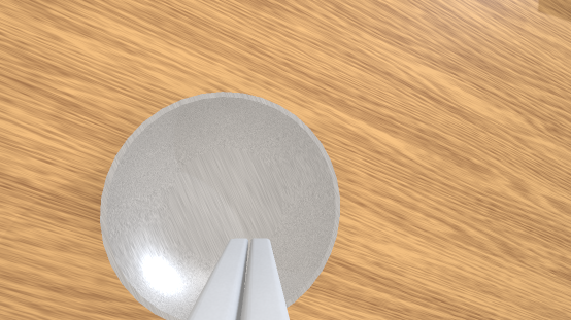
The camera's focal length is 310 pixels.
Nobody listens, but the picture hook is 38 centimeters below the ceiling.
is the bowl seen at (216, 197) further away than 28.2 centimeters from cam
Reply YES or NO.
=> NO
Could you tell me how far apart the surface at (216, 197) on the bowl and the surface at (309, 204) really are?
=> 6 centimeters
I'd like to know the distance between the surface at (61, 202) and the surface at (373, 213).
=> 20.3 centimeters
